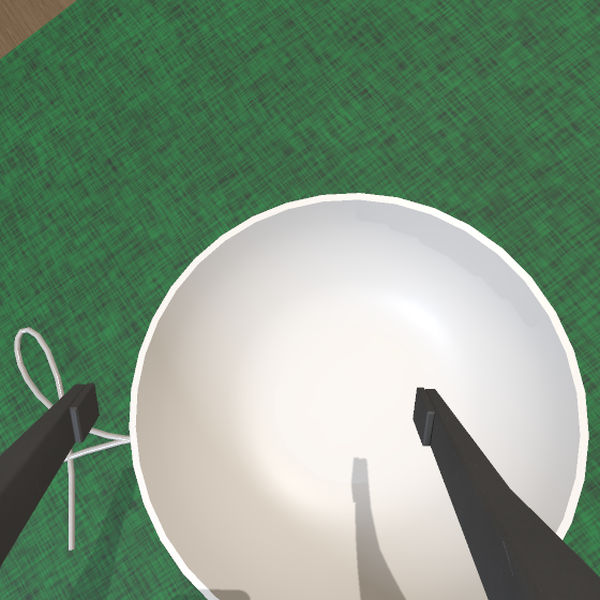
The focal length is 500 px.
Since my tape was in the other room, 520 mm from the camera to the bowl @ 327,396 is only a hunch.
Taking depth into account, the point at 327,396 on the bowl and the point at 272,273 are 68 mm apart.
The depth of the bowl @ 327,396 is 250 mm.
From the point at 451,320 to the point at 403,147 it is 99 mm.
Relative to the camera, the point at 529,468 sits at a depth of 204 mm.
